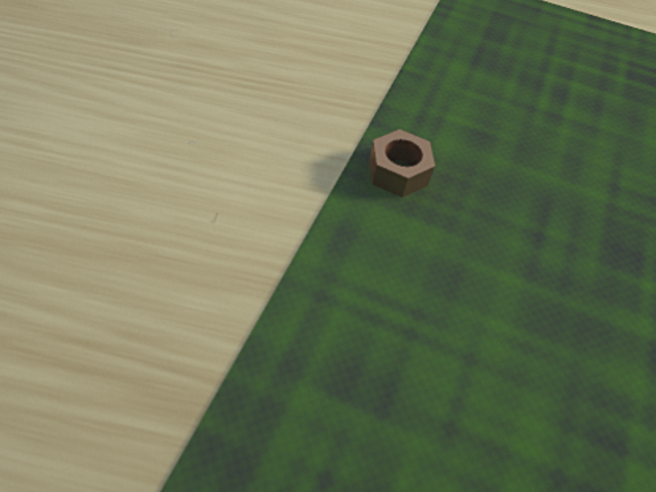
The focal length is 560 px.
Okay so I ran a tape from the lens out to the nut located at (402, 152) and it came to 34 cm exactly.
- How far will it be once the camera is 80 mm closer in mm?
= 260
